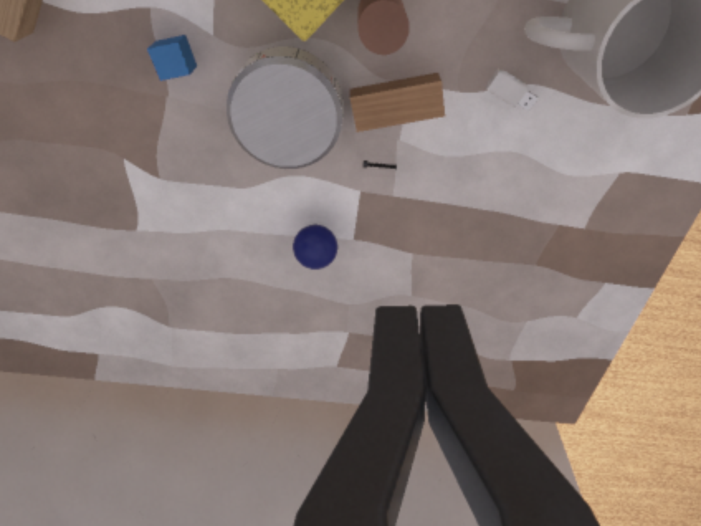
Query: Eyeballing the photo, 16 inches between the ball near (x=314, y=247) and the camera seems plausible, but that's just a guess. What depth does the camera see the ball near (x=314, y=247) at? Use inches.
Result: 18
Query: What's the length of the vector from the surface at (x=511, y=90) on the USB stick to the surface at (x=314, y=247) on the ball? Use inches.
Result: 8
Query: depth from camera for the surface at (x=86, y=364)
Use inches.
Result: 24
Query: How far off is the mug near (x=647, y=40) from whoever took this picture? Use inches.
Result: 16
